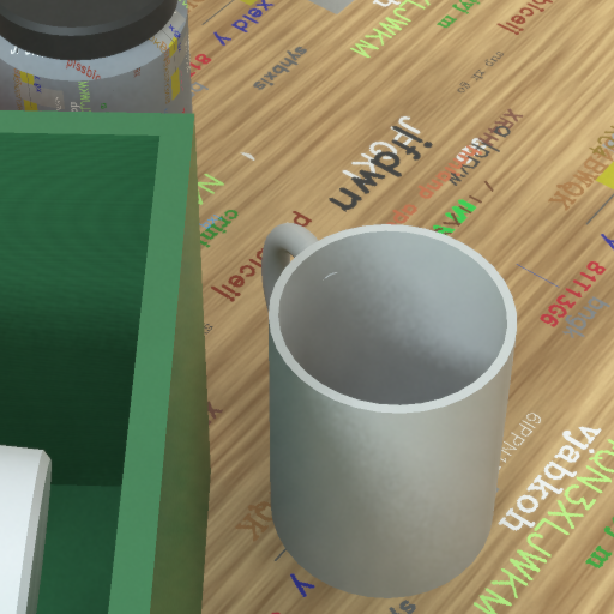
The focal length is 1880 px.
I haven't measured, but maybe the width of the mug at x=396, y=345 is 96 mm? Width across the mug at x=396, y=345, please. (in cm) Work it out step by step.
Depth ≈ 58.1 cm
Edges: (270, 410), (505, 410)
Size in the image = 505 - 270 = 235 px
Physical size = depth * size in the image / focal length = 58.1 * 235 / 1880 = 7.3 cm
